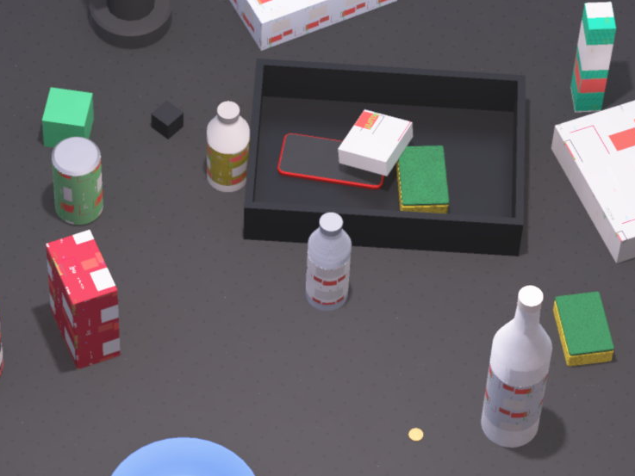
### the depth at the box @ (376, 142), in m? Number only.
4

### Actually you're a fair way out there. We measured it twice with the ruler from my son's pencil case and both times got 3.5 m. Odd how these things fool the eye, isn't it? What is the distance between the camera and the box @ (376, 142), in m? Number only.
3.5

